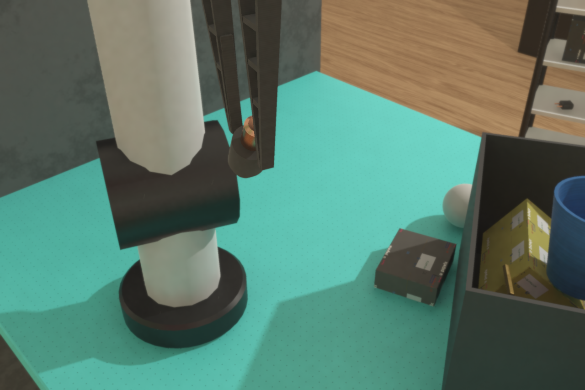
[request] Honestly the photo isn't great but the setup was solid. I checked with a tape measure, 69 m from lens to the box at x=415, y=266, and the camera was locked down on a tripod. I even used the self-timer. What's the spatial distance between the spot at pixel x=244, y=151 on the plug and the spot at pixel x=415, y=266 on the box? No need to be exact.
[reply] 50 cm
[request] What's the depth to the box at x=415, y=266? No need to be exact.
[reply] Roughly 69 cm. The 69 m figure must have the wrong number or unit.
